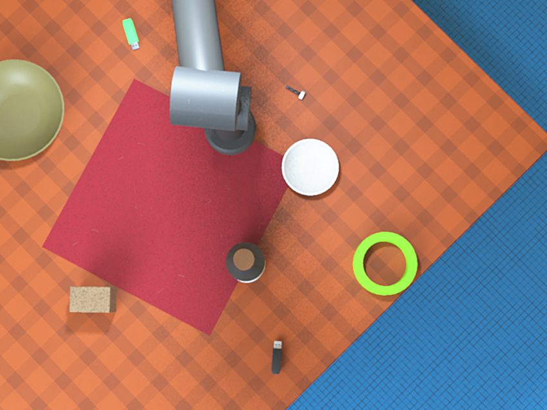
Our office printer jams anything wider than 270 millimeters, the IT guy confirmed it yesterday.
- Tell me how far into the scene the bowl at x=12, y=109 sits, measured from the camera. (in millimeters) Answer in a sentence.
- Along the camera's viewing axis, the bowl at x=12, y=109 is 1563 millimeters out.
